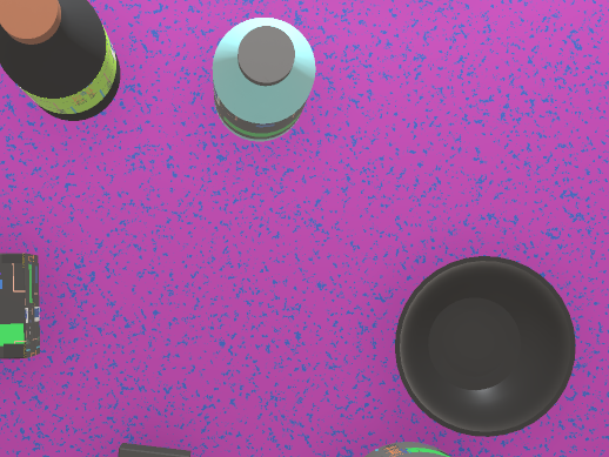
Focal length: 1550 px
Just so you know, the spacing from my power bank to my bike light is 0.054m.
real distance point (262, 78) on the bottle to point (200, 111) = 0.181m
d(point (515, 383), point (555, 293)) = 0.07m
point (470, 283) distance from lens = 0.978m
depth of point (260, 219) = 0.986m
